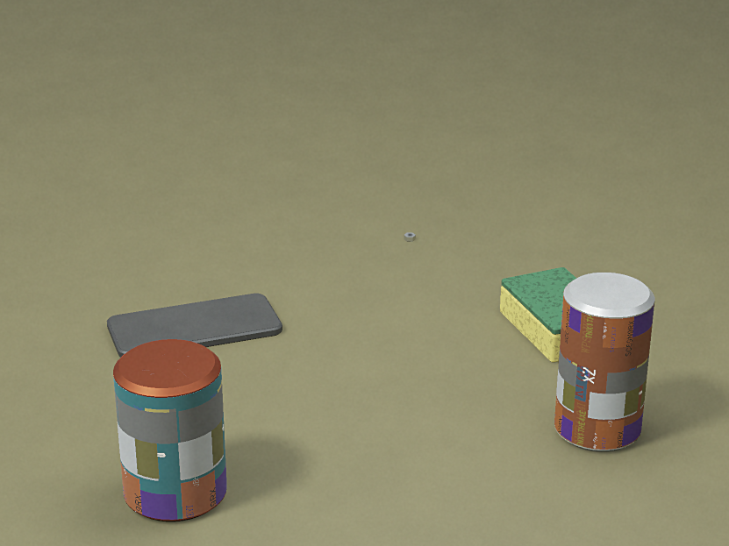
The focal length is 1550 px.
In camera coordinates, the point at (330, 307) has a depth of 136.7 centimeters.
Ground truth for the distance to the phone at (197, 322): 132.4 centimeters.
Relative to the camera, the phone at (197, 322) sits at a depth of 132.4 centimeters.
